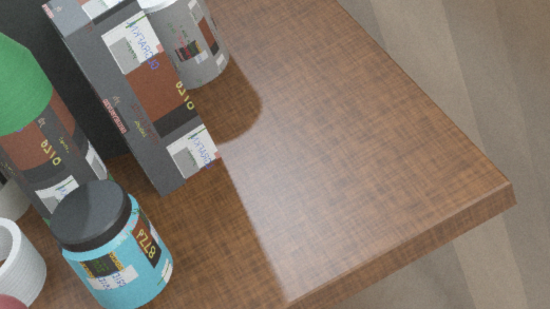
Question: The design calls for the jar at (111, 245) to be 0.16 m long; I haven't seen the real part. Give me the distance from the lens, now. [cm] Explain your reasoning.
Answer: Real size ≈ 11.2 cm
Edge pixels: (74, 190), (148, 301)
Size in pixels = √((148 - 74)² + (301 - 190)²) = 133 px
Focal length ≈ 1000 px
Depth = focal length × real size / size in pixels = 1000 × 11.2 / 133 = 84.2 cm
